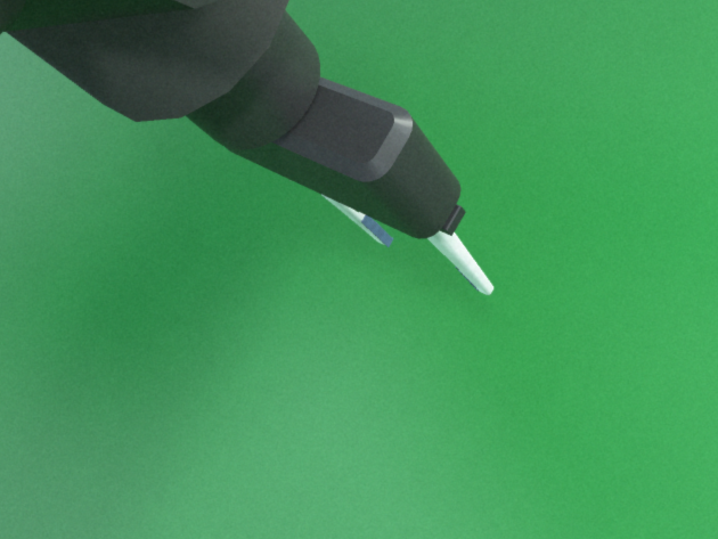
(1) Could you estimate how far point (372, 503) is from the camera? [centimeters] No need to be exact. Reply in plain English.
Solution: The distance from the camera to point (372, 503) is 61 centimetres.
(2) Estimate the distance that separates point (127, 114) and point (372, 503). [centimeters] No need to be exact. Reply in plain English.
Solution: From point (127, 114) to point (372, 503) it is 45 centimetres.
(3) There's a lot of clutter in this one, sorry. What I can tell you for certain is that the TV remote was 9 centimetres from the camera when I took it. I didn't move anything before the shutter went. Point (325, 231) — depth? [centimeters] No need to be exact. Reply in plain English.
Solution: The distance between the lens and point (325, 231) is 81 centimetres.
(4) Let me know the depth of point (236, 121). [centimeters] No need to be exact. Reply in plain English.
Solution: Point (236, 121) sits 24 centimetres from the camera.
